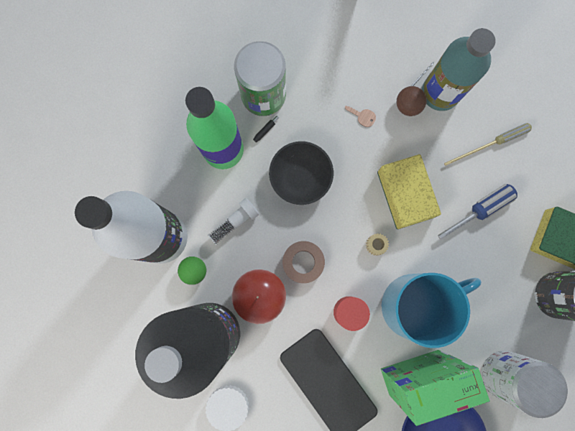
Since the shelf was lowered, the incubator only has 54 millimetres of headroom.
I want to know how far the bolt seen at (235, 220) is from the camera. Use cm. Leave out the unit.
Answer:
81.6
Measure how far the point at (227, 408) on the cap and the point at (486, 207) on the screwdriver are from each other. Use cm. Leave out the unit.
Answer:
45.2
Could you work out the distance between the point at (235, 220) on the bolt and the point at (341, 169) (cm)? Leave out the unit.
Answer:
17.1
